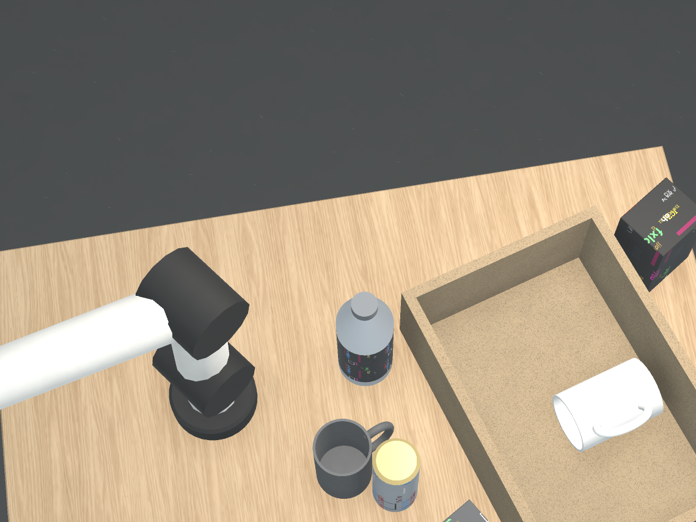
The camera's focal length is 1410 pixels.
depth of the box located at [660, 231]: 1.66 m
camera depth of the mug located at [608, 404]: 1.63 m
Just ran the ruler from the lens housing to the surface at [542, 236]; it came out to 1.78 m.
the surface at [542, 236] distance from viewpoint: 1.78 m
